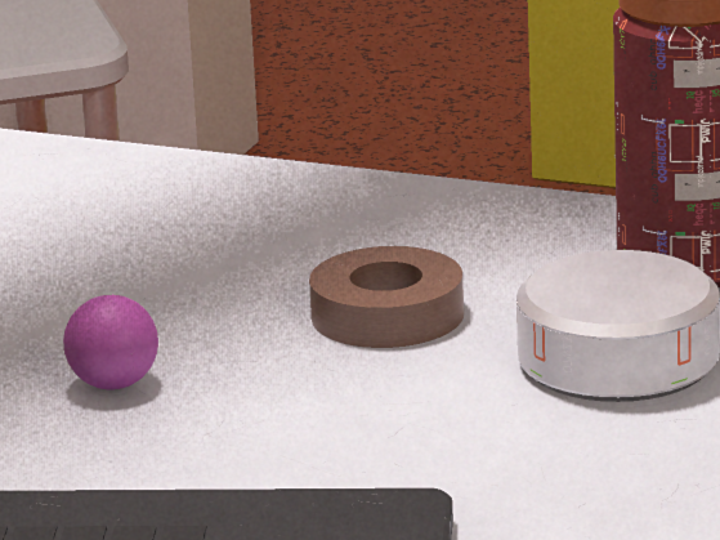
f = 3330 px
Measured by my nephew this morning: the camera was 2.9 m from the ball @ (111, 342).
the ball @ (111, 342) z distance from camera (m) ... 2.9
